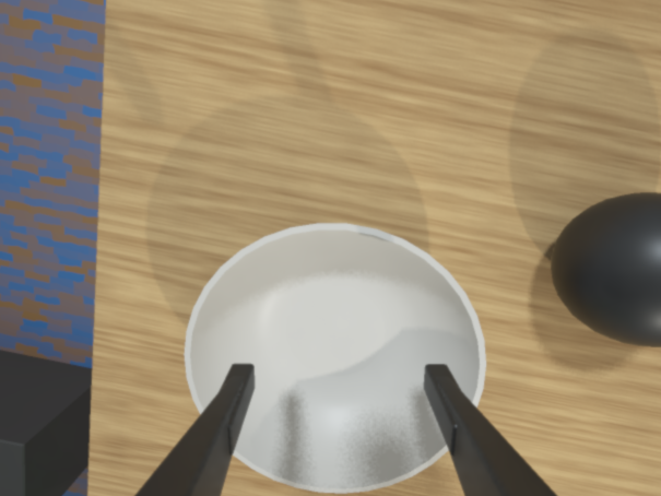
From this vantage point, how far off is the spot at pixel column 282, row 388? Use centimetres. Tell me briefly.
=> 22.4 cm, roughly.
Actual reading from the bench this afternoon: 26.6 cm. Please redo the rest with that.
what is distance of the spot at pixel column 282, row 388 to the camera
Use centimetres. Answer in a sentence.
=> It's 26.6 cm.
